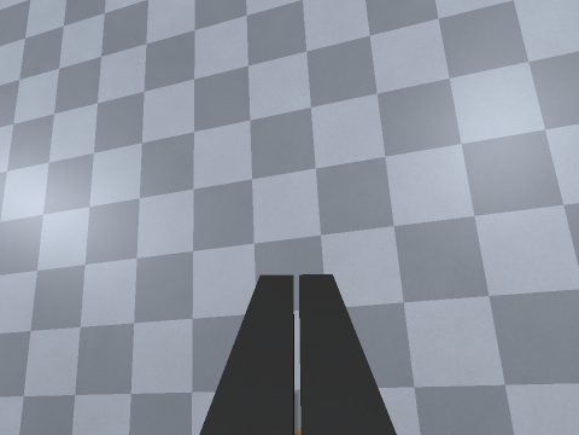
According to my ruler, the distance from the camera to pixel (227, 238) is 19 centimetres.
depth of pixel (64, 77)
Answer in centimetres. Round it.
25 centimetres.
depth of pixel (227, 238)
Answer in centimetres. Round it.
19 centimetres.
